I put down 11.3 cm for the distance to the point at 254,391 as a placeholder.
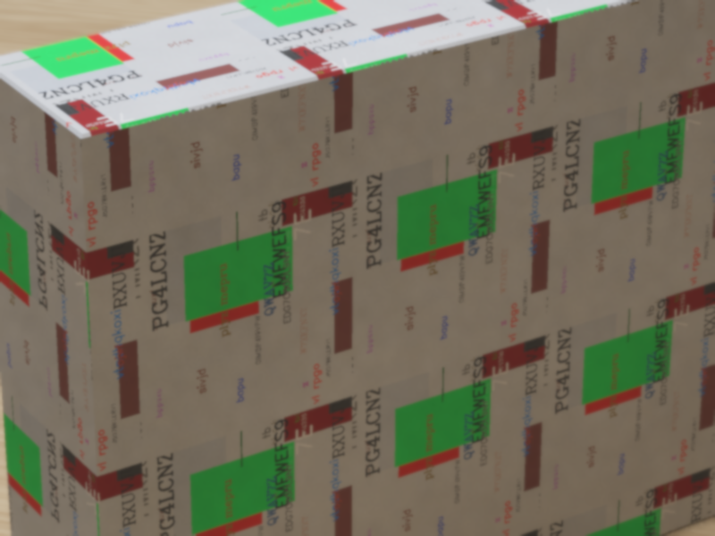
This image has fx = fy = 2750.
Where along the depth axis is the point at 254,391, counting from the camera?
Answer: 71.4 cm
